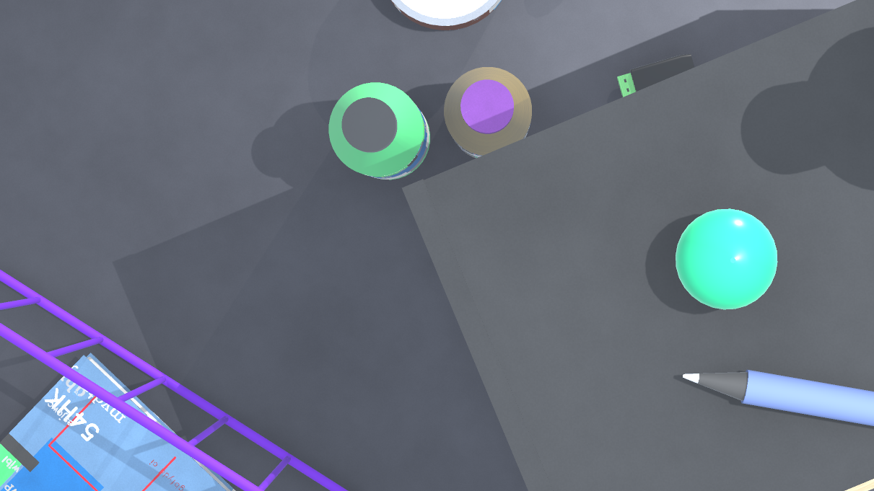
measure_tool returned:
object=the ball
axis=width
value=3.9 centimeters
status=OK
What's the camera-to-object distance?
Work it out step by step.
Actual span ≈ 3.9 cm, as given
Edge pixels: (675, 259), (776, 259)
Span in the image = 776 - 675 = 101 px
Focal length ≈ 1740 px
Depth = focal length · actual span / span in the image = 1740 · 3.9 / 101 = 67.2 cm
